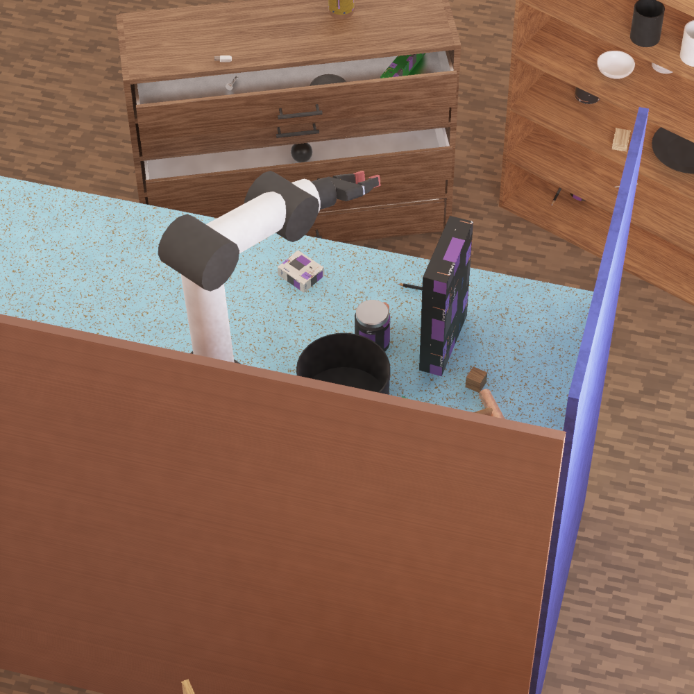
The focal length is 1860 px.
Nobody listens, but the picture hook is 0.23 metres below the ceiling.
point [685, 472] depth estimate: 4.94 metres
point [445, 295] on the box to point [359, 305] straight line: 0.27 metres
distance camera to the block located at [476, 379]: 4.03 metres
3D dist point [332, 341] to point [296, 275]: 0.27 metres
